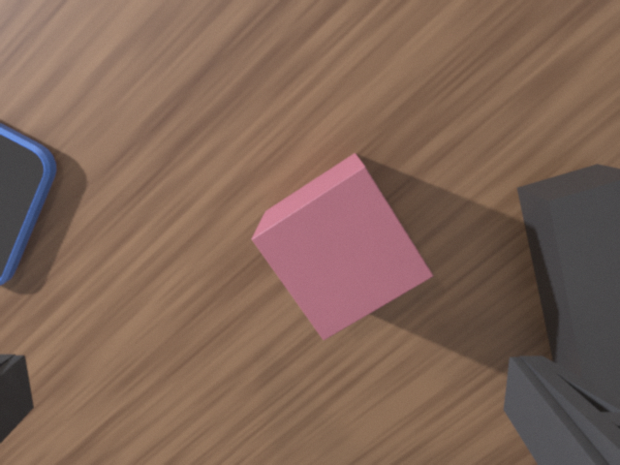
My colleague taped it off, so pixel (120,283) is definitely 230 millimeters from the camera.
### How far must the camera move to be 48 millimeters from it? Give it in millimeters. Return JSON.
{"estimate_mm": 182}

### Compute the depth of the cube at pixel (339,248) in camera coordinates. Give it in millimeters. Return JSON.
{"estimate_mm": 173}

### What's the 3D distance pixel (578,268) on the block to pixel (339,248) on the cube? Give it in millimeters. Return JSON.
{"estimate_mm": 99}

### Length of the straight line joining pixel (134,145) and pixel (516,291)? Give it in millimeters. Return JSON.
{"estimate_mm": 189}

